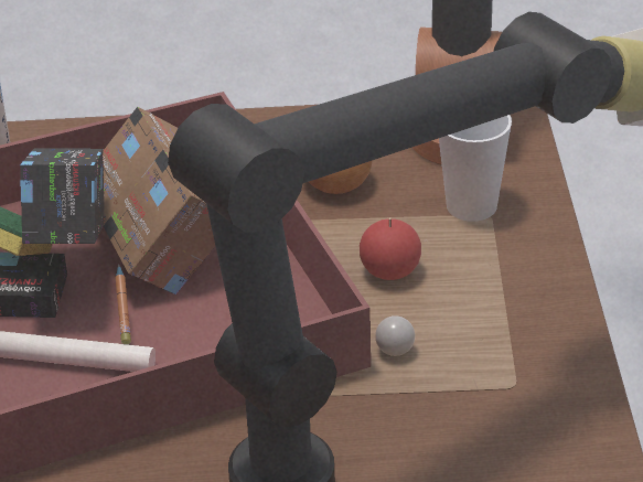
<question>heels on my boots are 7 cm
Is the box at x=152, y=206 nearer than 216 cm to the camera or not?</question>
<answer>Yes.</answer>
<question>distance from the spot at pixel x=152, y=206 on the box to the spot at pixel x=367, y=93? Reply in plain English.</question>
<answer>The straight-line distance between the spot at pixel x=152, y=206 on the box and the spot at pixel x=367, y=93 is 42 cm.</answer>
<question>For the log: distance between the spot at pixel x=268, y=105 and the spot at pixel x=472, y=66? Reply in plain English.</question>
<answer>A straight line from the spot at pixel x=268, y=105 to the spot at pixel x=472, y=66 would be 217 cm long.</answer>
